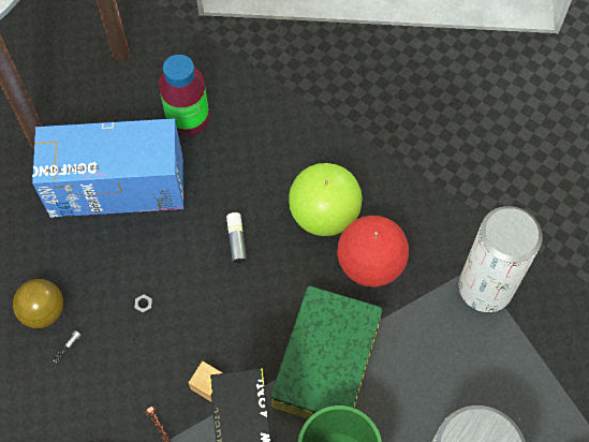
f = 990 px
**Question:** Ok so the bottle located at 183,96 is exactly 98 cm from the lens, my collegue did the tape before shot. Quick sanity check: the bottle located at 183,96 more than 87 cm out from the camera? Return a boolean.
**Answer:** True

